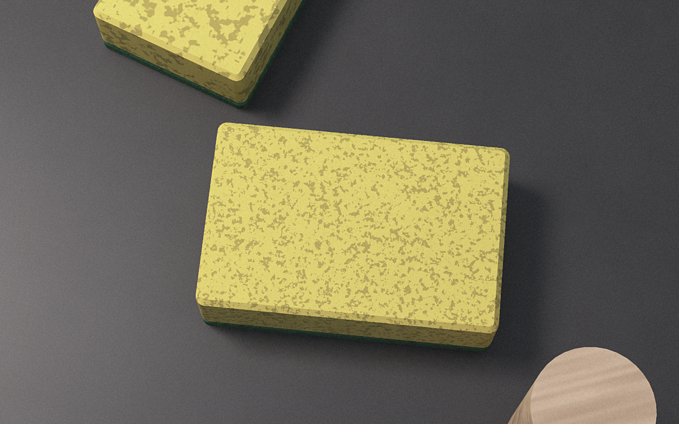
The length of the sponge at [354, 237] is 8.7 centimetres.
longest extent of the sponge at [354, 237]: 8.7 centimetres
